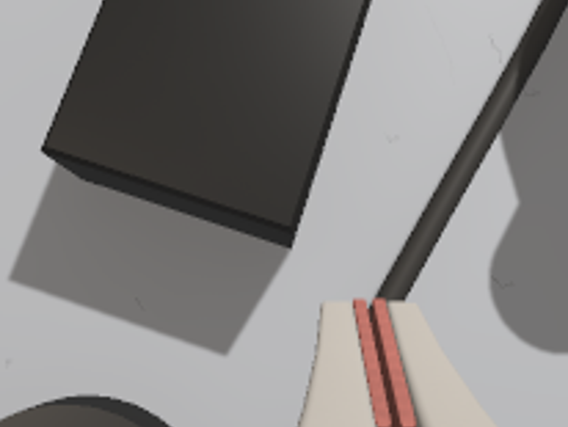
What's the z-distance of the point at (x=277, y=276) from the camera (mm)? Roughly 183 mm
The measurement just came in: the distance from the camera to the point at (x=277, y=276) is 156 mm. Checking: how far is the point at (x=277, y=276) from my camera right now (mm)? 156 mm
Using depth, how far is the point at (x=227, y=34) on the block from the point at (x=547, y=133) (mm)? Roughly 77 mm
